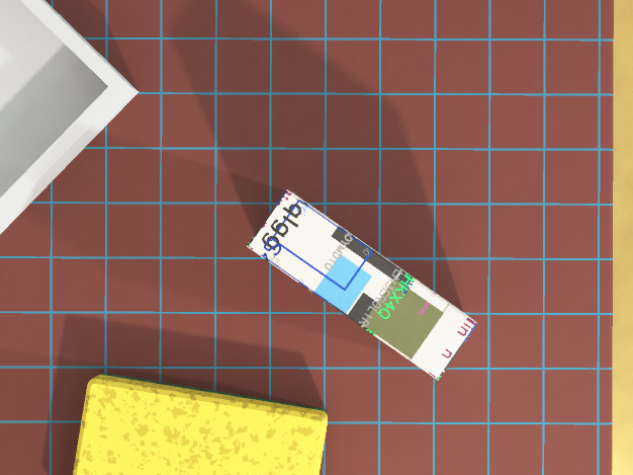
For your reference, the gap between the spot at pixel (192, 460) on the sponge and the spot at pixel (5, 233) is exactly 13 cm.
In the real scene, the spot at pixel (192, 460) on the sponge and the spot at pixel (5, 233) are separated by 13 cm, point to point.
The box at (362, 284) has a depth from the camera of 57 cm.
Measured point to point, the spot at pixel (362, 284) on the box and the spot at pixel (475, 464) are 12 cm apart.
